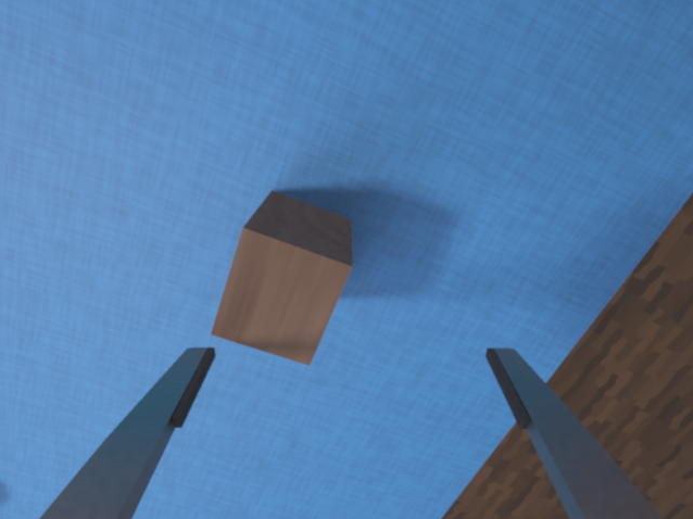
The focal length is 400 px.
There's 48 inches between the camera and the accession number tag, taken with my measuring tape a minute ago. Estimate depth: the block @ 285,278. 5.3 inches
